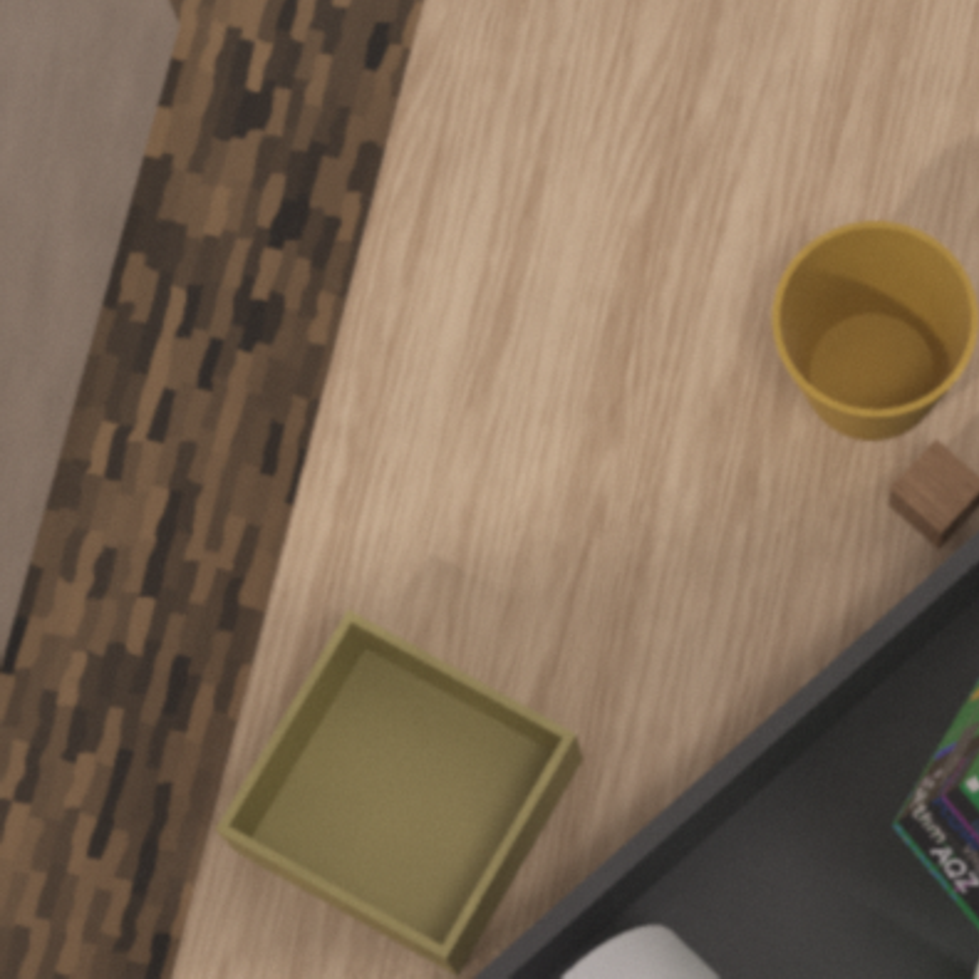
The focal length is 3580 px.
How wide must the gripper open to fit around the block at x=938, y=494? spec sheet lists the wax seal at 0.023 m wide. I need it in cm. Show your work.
Depth ≈ 149.3 cm
Edge pixels: (909, 469), (967, 520)
Size in pixels = √((967 - 909)² + (520 - 469)²) = 77 px
Real size = depth × size in pixels / focal length = 149.3 × 77 / 3580 = 3.2 cm
